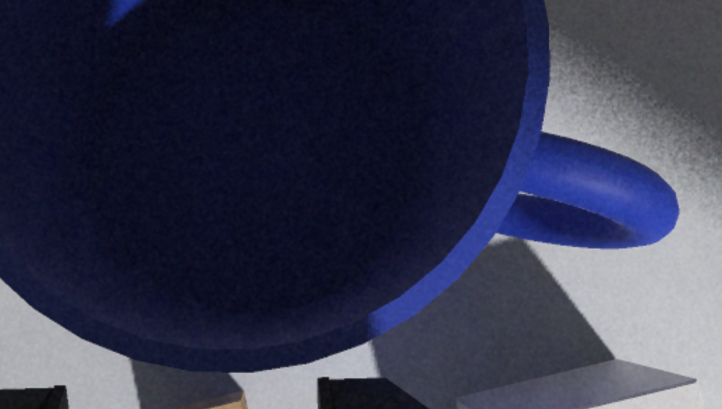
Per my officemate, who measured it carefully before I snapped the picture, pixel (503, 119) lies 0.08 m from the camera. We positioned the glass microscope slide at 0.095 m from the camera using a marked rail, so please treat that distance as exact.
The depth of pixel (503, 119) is 0.08 m.
